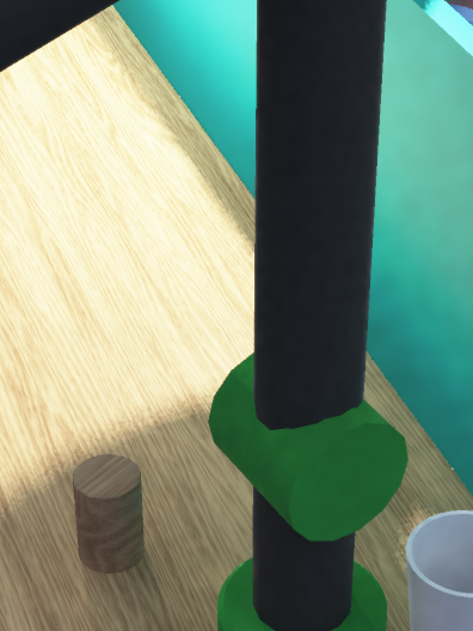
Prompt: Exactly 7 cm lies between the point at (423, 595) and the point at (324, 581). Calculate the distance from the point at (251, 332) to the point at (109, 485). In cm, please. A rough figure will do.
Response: 30 cm.

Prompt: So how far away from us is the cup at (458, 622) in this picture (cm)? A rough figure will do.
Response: 103 cm.

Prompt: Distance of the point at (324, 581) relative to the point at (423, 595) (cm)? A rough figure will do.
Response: 7 cm.

